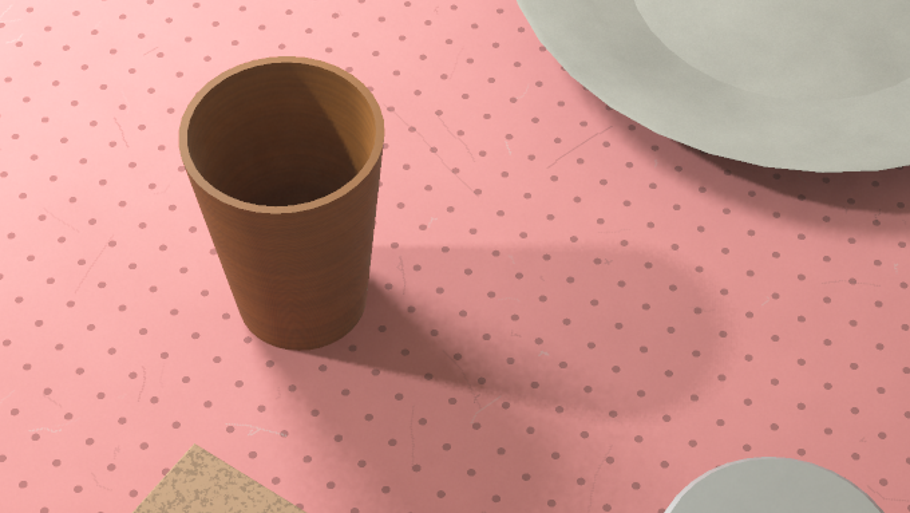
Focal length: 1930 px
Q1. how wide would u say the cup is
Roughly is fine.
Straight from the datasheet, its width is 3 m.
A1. It looks closer to 3 inches, so I'd double-check that 3 m.

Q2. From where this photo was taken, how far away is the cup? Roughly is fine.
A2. About 29 inches

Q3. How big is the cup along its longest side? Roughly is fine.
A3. About 4 inches

